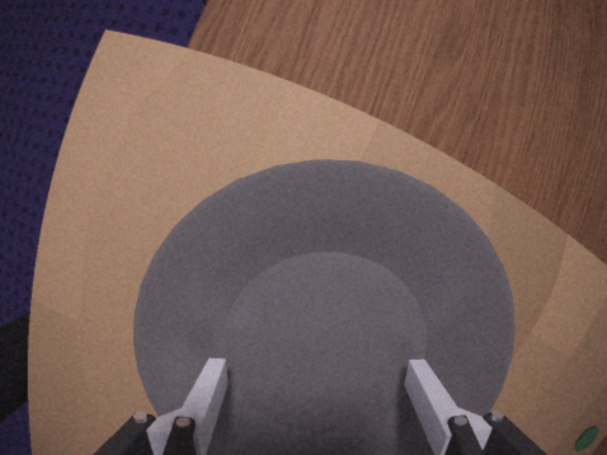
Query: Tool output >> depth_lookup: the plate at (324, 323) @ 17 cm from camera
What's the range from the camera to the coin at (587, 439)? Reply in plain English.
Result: Seen from the camera, the coin at (587, 439) lies at a depth of 18.1 cm.
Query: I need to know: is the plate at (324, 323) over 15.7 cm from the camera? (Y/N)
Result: Y
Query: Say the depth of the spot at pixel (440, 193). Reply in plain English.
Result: Along the camera's viewing axis, the spot at pixel (440, 193) is 13.8 cm out.
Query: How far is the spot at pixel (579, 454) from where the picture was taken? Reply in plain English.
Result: In camera coordinates, the spot at pixel (579, 454) has a depth of 18.6 cm.
